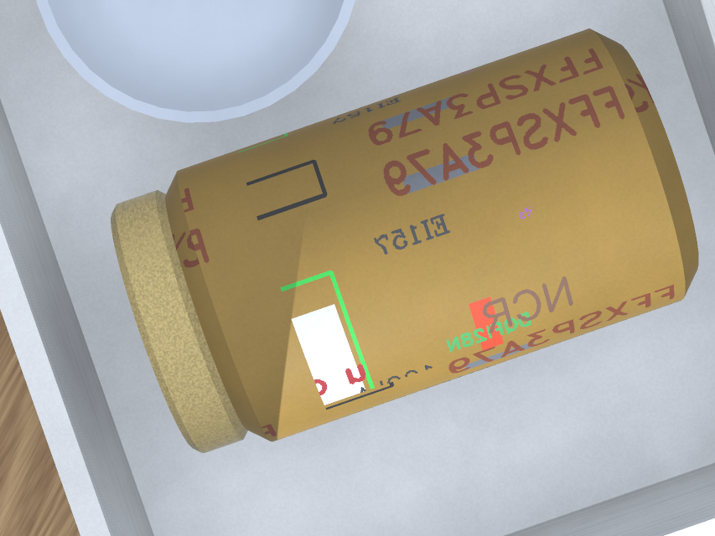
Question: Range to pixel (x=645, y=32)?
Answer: Approximately 0.584 metres

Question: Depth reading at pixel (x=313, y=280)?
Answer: Approximately 0.51 metres

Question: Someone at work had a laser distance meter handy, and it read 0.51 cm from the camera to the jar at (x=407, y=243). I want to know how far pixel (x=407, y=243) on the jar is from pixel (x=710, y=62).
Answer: Approximately 0.101 metres

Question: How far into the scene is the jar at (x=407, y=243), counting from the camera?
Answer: That 0.51 cm doesn't fit this picture. I'd estimate 0.51 metres.

